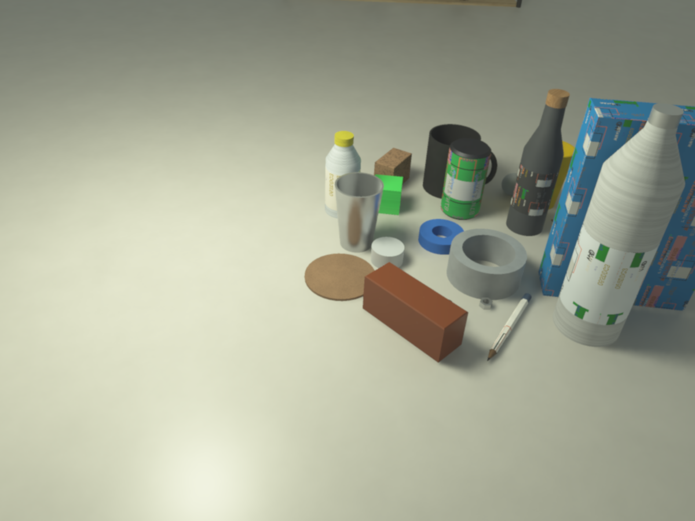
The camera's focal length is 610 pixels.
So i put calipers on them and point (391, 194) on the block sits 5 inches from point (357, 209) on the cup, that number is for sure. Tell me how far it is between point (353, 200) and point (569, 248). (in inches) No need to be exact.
About 11 inches.
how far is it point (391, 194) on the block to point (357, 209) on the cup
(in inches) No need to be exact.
5 inches.
